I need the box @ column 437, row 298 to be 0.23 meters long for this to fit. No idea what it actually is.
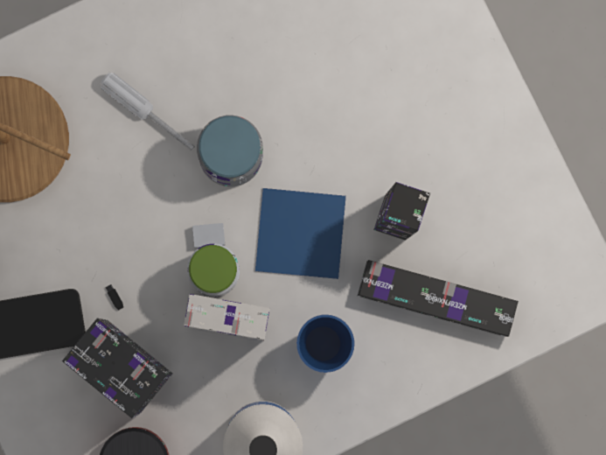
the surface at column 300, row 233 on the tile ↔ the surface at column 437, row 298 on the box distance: 0.19 meters
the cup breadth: 0.07 meters
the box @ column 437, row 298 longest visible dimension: 0.19 meters
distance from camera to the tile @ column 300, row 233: 2.41 meters
